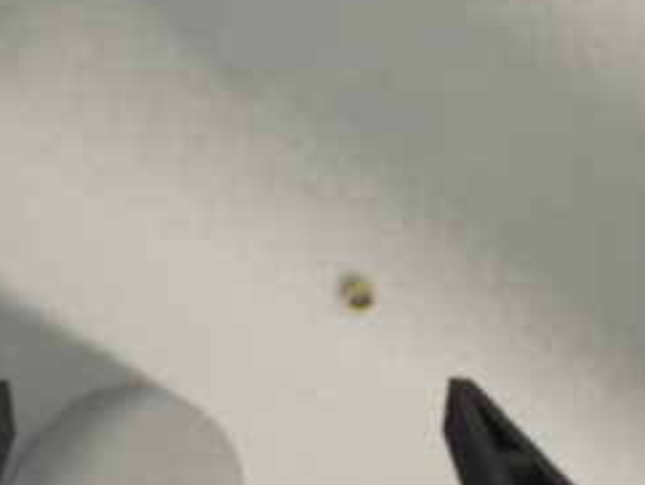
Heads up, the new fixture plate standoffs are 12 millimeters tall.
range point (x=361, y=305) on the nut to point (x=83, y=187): 99 millimeters
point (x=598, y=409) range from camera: 273 millimeters
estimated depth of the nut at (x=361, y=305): 260 millimeters
